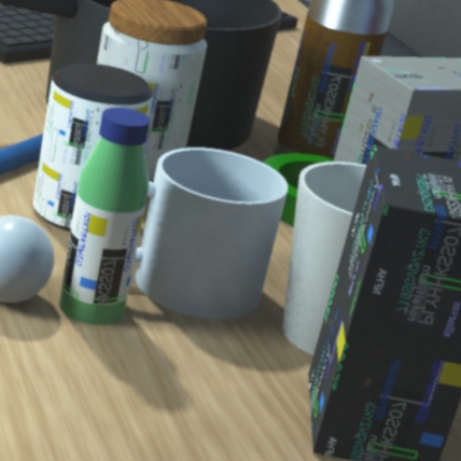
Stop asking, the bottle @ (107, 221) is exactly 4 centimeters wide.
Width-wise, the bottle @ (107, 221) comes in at 4 centimeters.
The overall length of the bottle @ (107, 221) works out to 13 centimeters.
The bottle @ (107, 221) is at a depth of 75 centimeters.
